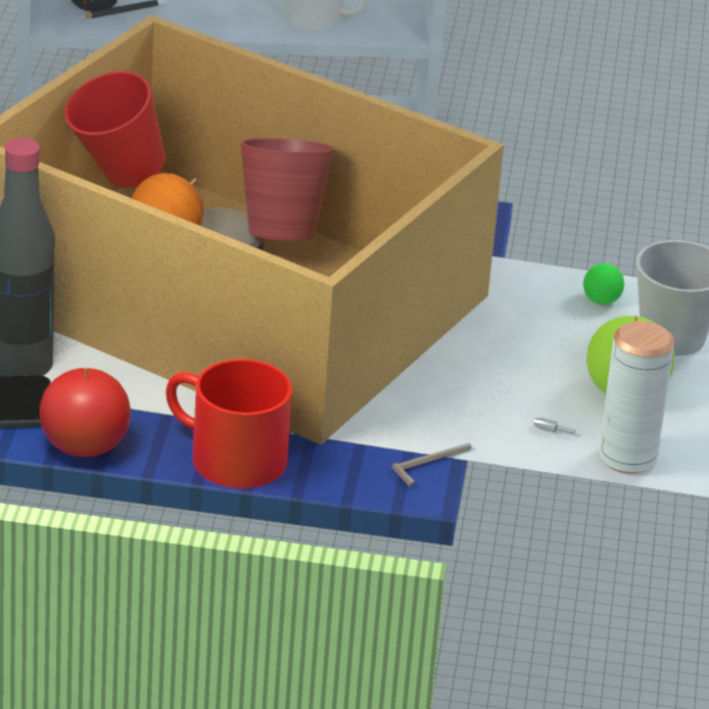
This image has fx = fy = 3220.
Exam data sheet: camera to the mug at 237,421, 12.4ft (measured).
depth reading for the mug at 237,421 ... 12.4ft
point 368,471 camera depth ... 12.7ft
